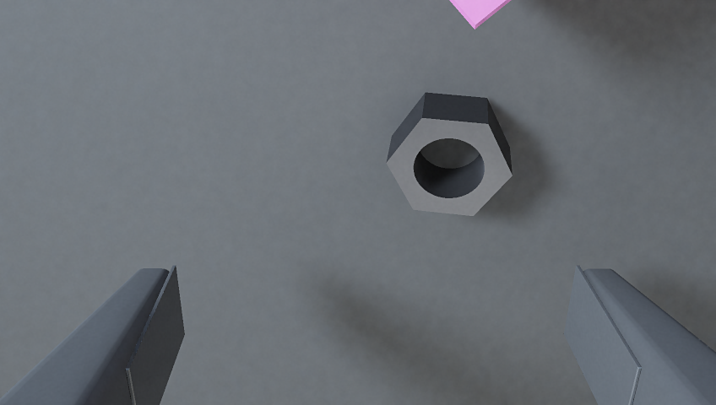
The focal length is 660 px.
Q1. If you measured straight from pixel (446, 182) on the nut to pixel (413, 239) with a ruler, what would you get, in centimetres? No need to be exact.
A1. 2

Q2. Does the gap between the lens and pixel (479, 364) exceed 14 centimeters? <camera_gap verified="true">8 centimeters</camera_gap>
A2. No

